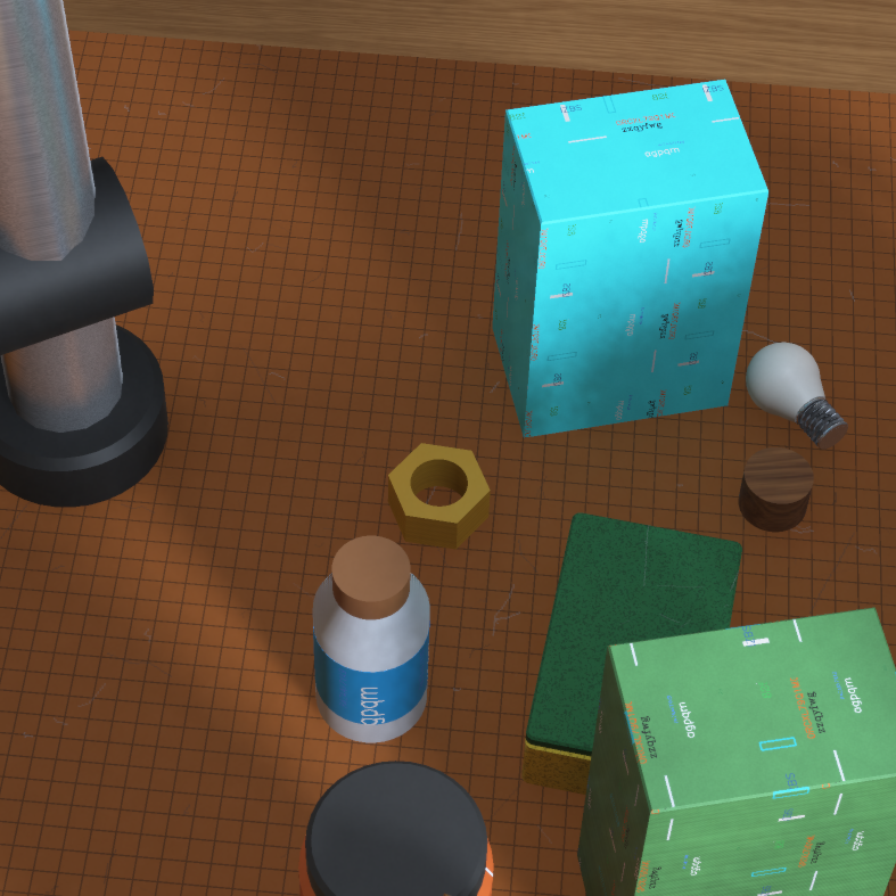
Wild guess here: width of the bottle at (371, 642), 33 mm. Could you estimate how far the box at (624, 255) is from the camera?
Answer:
Seen from the camera, the box at (624, 255) lies at a depth of 1004 mm.
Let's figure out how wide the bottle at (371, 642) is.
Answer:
Measured across, the bottle at (371, 642) comes to 45 mm.
